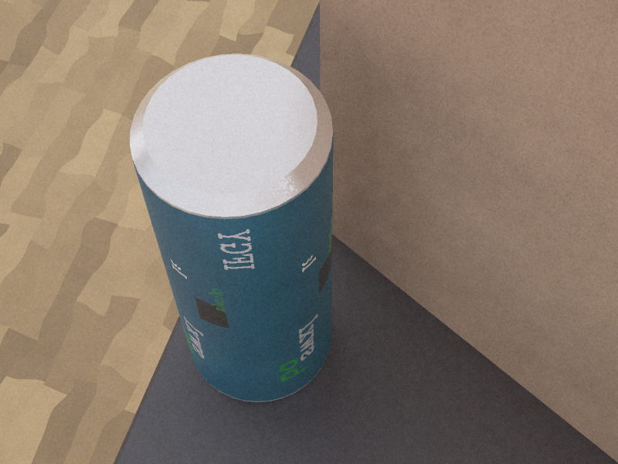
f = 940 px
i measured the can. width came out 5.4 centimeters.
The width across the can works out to 5.4 centimeters.
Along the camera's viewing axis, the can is 24.6 centimeters out.
